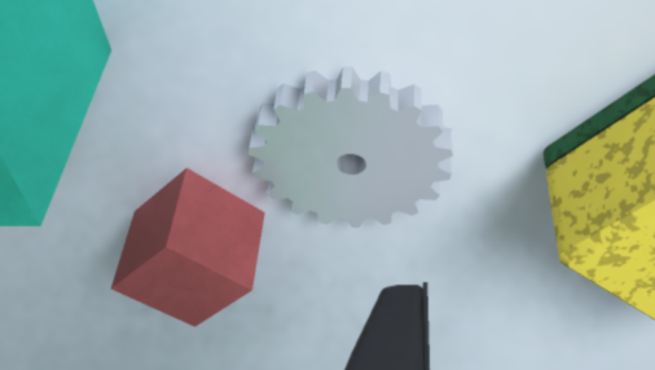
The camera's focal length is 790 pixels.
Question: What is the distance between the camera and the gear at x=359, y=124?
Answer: 19.5 centimeters.

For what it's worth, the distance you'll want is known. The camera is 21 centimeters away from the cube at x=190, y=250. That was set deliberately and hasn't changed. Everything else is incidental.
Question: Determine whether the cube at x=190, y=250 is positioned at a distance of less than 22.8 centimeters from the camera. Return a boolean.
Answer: True

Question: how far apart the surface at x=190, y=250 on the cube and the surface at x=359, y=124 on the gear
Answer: 5.6 centimeters.

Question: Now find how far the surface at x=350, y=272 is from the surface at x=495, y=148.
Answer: 7.1 centimeters.

